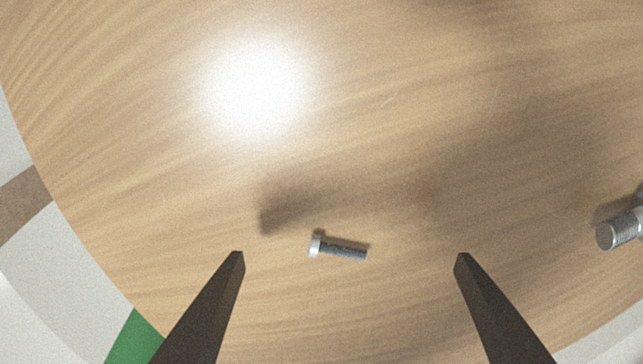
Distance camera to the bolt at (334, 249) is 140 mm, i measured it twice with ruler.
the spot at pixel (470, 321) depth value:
183 mm
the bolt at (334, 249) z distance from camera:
140 mm
